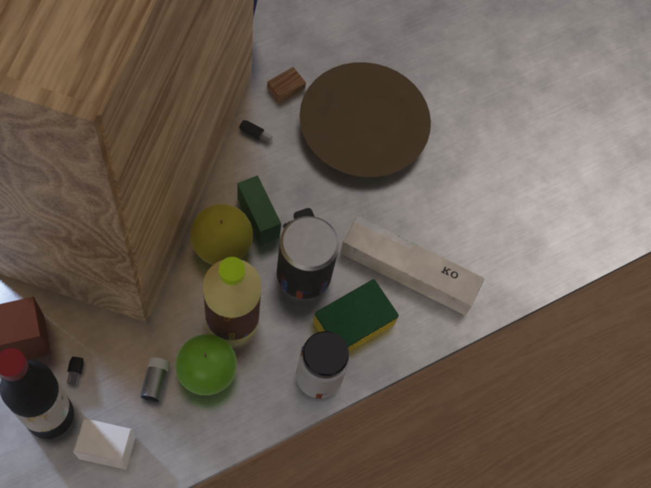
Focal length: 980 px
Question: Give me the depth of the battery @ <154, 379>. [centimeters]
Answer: 120.7

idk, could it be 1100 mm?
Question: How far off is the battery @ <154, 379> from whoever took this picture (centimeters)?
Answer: 120.7

